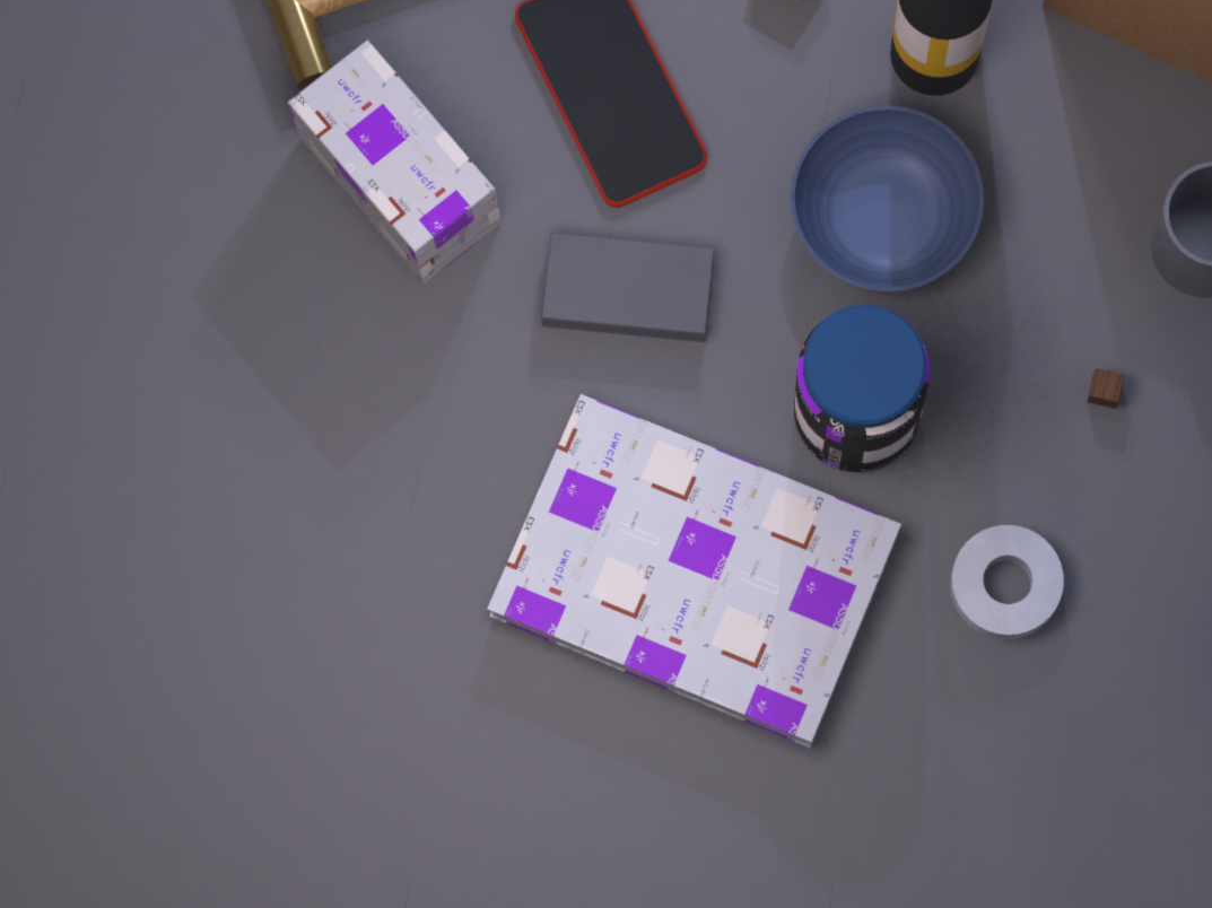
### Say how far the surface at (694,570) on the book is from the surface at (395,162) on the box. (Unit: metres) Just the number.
0.32

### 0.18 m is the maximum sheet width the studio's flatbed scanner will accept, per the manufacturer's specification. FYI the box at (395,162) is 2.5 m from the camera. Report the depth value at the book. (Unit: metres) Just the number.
2.49

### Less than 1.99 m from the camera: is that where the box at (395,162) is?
No

